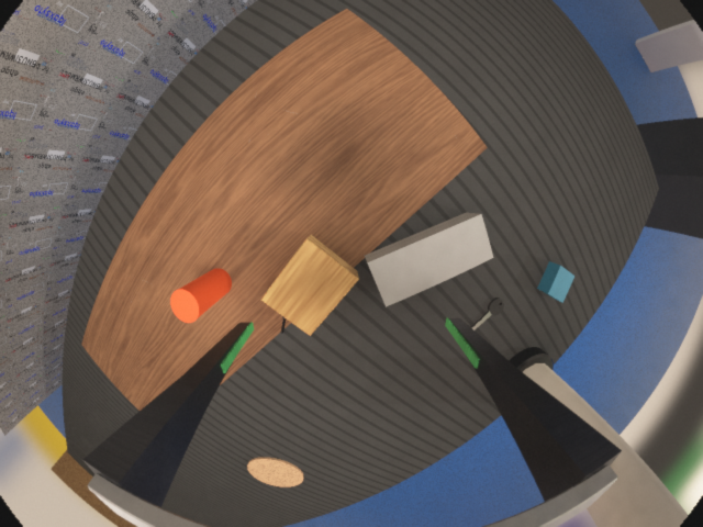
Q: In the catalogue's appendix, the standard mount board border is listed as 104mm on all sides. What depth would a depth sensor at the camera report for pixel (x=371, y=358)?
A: about 265mm
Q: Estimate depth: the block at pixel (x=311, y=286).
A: about 214mm
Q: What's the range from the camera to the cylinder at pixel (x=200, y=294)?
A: about 180mm
